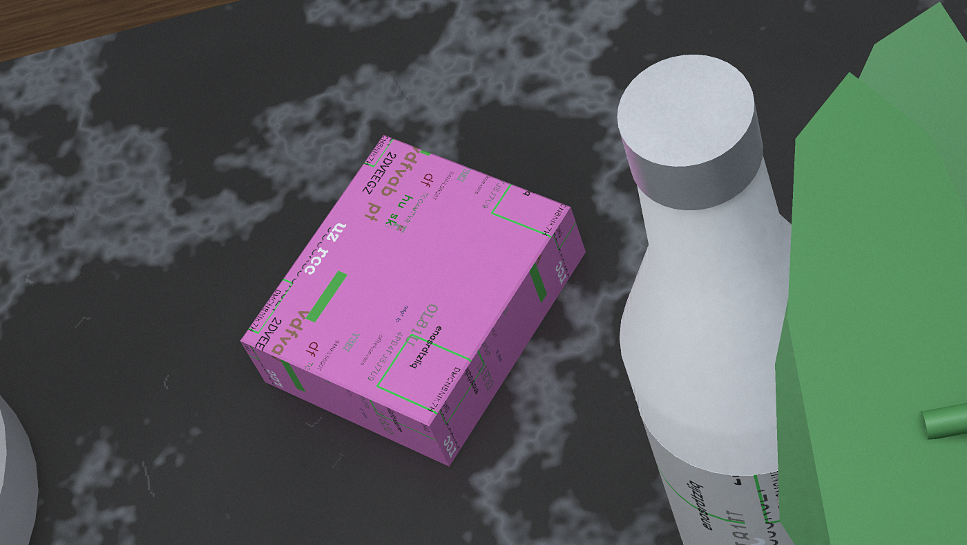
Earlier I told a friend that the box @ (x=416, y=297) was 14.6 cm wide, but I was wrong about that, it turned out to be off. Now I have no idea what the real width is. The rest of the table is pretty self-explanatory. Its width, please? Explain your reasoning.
Depth ≈ 73.1 cm
Edges: (317, 230), (518, 358)
Span in the image = √((518 − 317)² + (358 − 230)²) = 238 px
Focal length ≈ 2210 px
True span = depth × span in the image / focal length = 73.1 × 238 / 2210 = 7.9 cm
